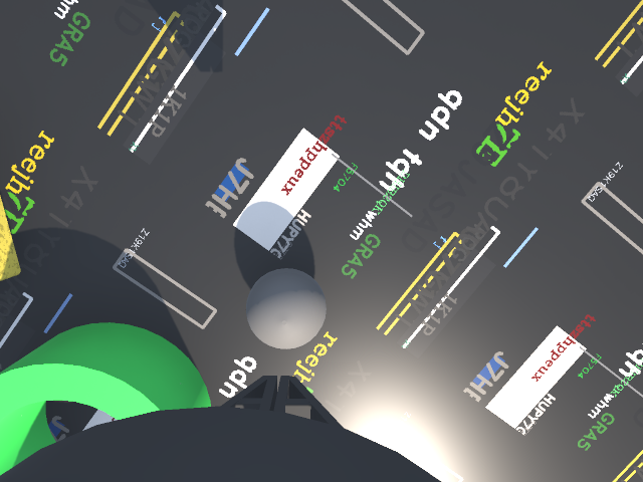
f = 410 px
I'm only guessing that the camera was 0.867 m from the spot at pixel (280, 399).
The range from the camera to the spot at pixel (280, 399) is 0.108 m.
